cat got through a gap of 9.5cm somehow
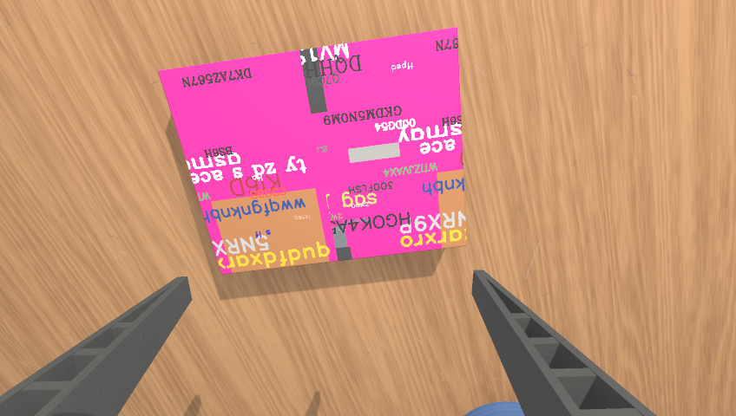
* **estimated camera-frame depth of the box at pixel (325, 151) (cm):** 21
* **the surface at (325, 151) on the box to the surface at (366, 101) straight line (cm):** 3.5
